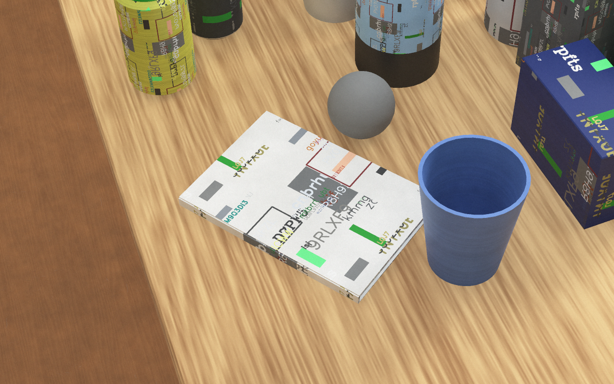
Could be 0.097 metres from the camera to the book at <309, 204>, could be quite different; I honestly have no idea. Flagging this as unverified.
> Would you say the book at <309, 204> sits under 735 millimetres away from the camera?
no
